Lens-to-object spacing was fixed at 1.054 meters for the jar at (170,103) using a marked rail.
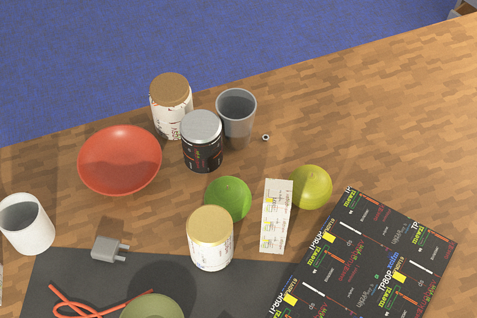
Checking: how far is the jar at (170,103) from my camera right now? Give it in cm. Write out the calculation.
Depth = 105.4 cm (from the question)
Answer: 105.4 cm
